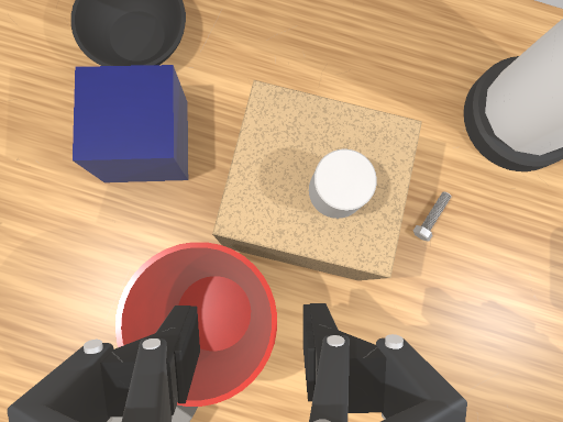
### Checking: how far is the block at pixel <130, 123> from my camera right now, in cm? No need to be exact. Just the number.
30

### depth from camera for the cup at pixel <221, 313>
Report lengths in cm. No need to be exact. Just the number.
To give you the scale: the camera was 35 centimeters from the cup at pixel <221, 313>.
35

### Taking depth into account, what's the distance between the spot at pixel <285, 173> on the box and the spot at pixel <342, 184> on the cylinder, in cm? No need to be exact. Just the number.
4

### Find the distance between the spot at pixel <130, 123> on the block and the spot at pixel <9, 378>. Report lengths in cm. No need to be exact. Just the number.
20

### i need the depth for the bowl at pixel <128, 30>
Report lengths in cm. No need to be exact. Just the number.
38

